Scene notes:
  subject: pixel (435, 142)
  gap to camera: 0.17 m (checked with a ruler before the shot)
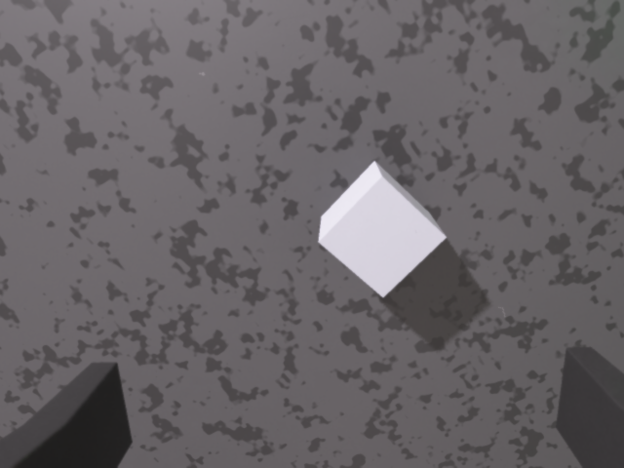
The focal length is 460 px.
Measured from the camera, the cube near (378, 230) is 0.15 m away.
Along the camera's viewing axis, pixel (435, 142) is 0.17 m out.
